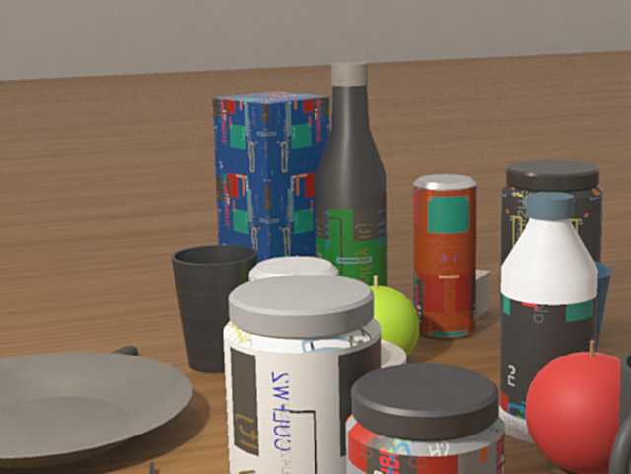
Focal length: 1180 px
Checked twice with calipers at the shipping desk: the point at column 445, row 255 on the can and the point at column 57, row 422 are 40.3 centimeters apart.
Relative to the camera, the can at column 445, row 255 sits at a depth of 113.7 centimeters.
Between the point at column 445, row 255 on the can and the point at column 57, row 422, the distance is 40.3 centimeters.
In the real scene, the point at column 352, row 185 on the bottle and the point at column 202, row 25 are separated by 351.1 centimeters, point to point.
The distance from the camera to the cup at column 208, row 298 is 105.5 centimeters.
